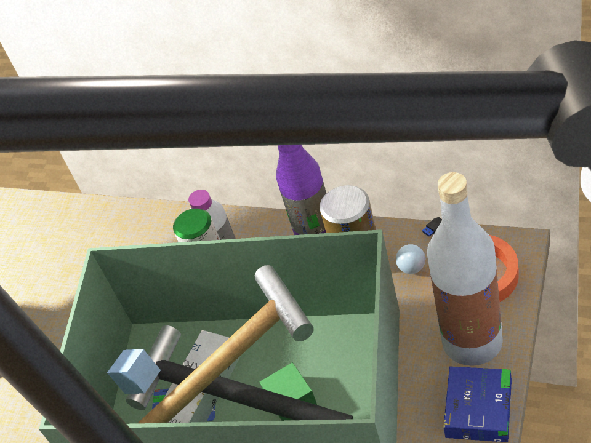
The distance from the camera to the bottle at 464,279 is 114 cm.
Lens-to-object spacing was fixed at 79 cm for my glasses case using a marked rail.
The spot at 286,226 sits 148 cm from the camera.
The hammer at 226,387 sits 124 cm from the camera.
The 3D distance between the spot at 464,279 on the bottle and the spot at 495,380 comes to 16 cm.
